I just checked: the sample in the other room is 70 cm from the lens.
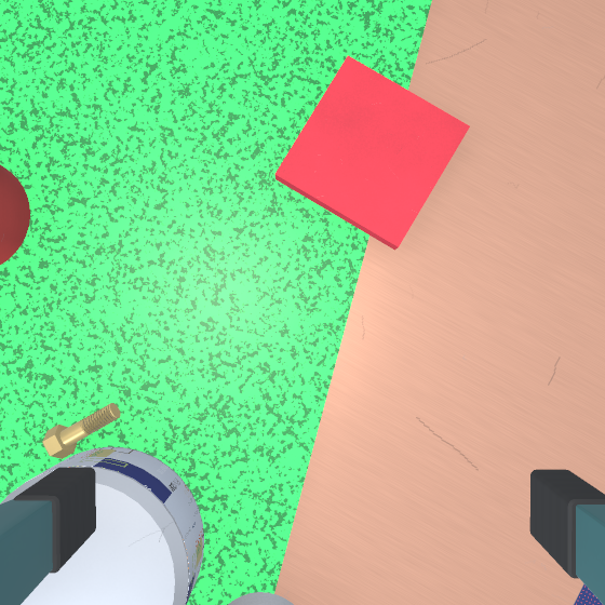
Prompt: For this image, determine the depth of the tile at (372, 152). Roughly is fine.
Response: 20 cm

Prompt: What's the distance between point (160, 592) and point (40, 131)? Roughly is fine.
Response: 21 cm

